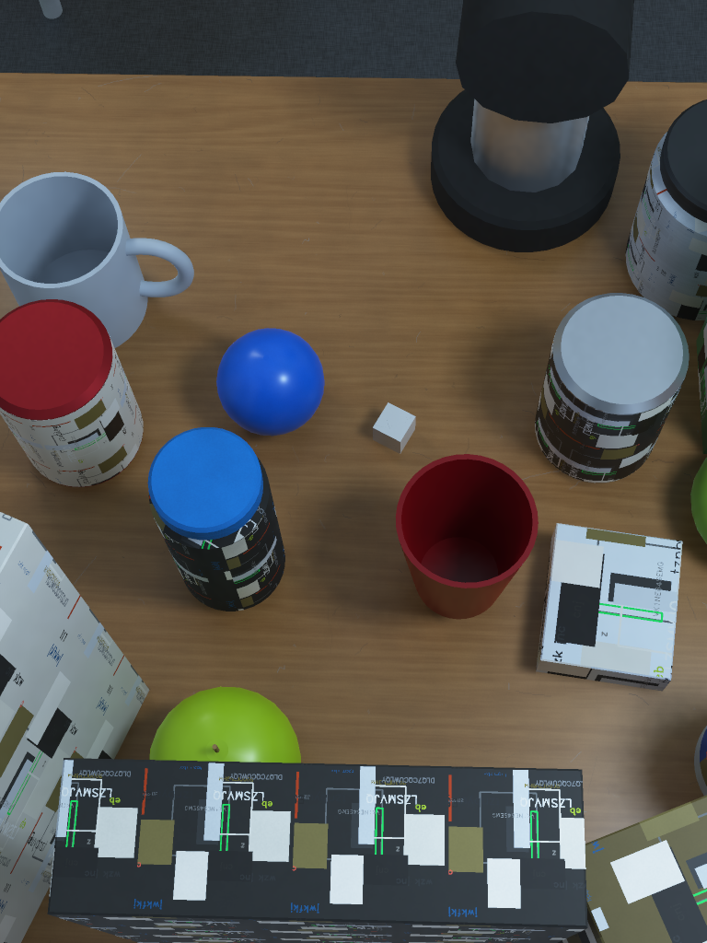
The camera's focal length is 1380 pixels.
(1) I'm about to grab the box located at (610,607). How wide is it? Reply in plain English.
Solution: Roughly 7.4 cm.
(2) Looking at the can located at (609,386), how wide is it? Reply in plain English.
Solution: That'd be about 7.1 cm.
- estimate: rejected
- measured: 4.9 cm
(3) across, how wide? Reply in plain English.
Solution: 4.9 cm wide.
